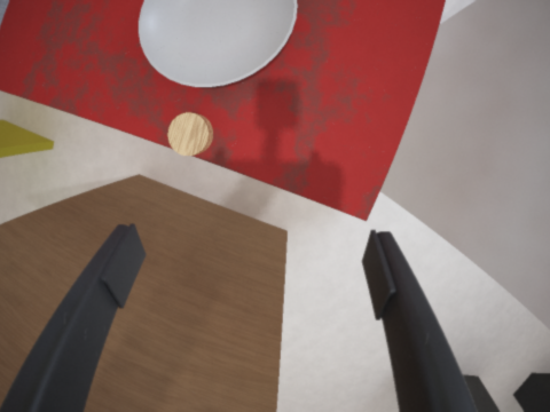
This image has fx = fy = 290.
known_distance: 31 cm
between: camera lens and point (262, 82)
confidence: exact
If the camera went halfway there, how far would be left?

15.5 cm

